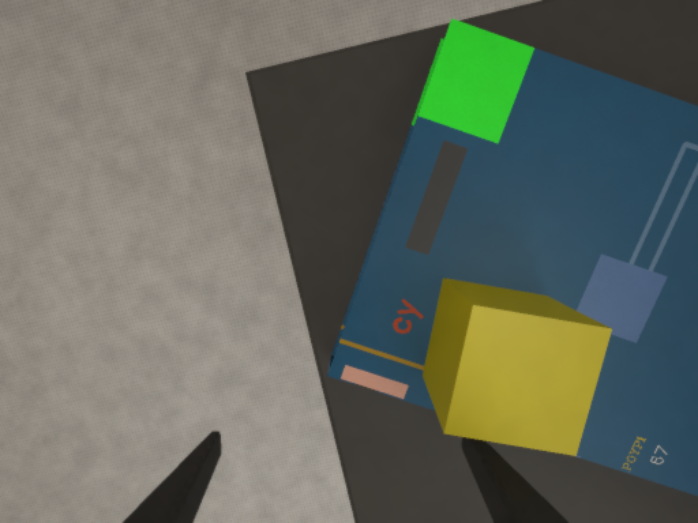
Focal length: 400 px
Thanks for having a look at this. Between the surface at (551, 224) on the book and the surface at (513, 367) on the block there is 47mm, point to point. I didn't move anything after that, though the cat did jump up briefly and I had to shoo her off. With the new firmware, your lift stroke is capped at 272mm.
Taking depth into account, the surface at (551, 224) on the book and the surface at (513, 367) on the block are 47mm apart.
